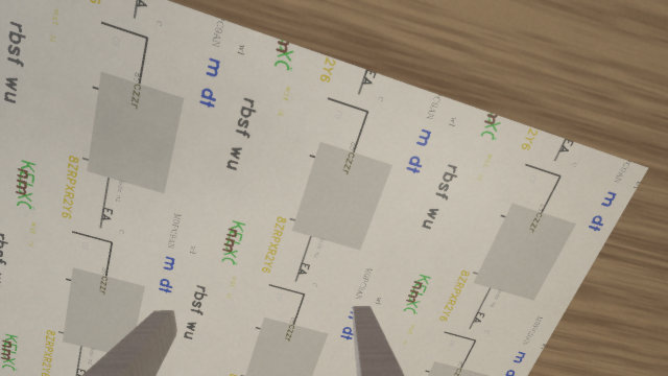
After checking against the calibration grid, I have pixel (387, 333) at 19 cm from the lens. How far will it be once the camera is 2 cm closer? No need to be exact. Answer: 17 cm.
